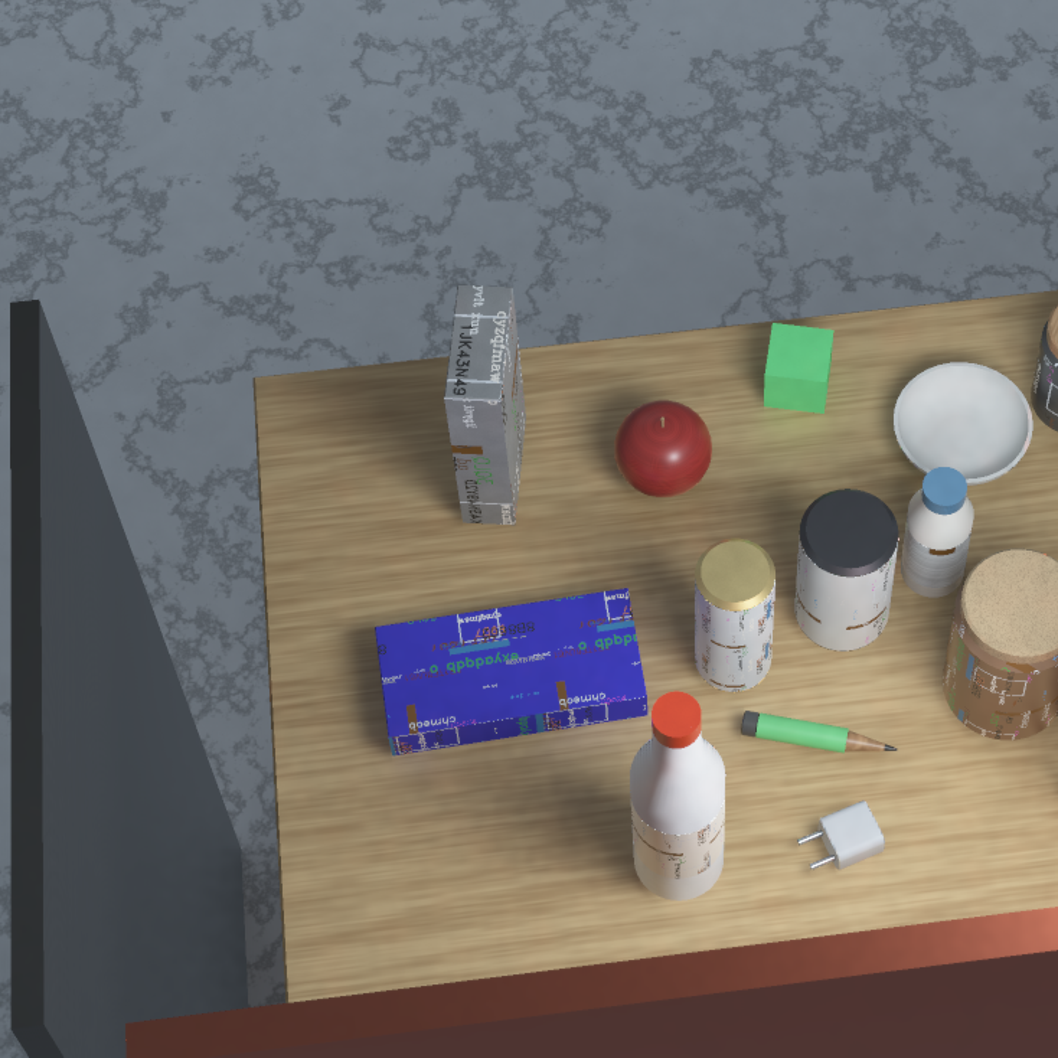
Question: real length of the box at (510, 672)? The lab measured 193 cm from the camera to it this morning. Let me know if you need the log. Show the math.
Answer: Depth = 193.0 cm (as stated)
Edge pixels: (382, 691), (639, 651)
Apparent size = √((639 - 382)² + (691 - 651)²) = 260 px
Focal length ≈ 2840 px
Actual size = depth × apparent size / focal length = 193.0 × 260 / 2840 = 17.7 cm
